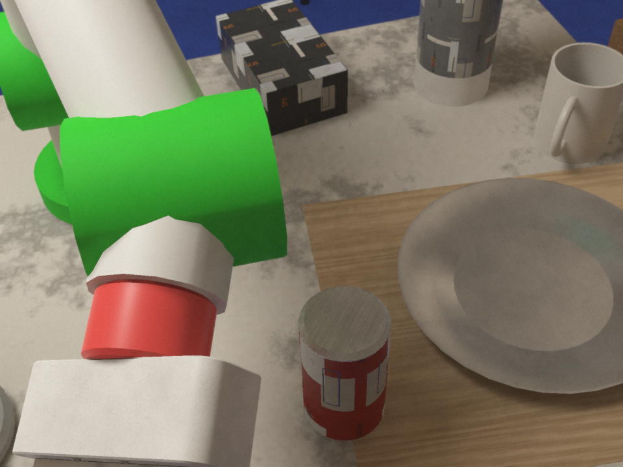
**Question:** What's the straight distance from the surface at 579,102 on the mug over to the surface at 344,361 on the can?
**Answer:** ~40.8 cm

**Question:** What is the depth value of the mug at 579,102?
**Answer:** ~78 cm

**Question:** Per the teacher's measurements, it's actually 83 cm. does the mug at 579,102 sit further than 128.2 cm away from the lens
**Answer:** no

